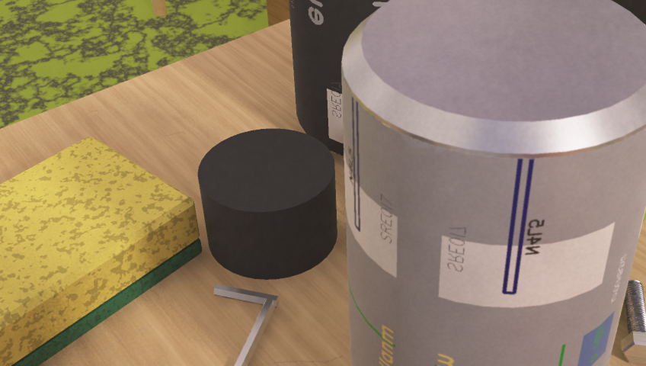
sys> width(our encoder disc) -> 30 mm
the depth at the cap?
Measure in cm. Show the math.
Actual span ≈ 4.4 cm
Opposite edges: (204, 214), (335, 193)
Apparent span = sqrt((335 - 204)^2 + (214 - 193)^2) = 133 px
Focal length ≈ 900 px
Distance from the camera = focal length * actual span / apparent span = 900 * 4.4 / 133 = 29.8 cm
